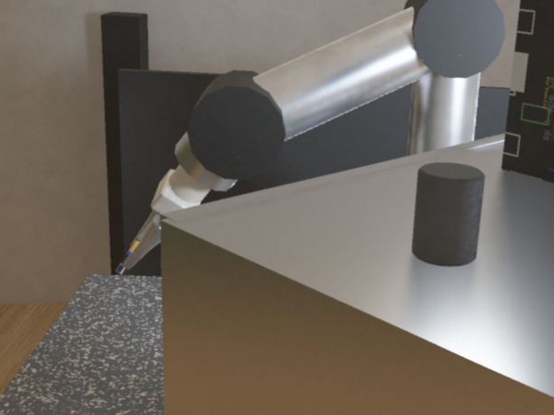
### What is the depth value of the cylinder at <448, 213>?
30 cm

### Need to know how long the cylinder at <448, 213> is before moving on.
4 cm

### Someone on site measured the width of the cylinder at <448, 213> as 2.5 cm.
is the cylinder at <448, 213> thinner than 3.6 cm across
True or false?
True

